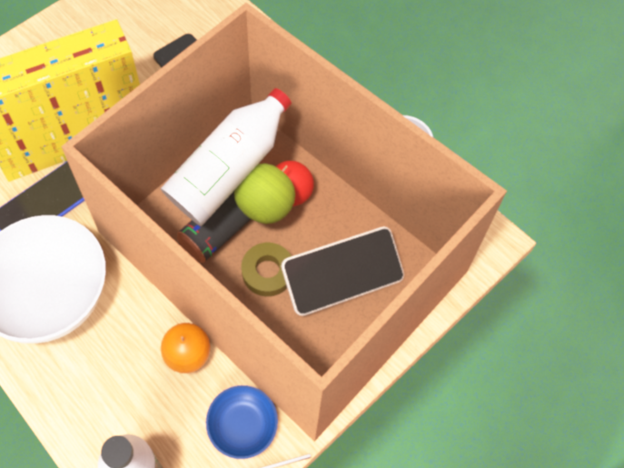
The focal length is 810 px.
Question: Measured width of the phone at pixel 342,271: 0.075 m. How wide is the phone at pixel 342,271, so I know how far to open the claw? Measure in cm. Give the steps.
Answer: Physical size = 7.5 cm (given)
So the width is 7.5 cm.
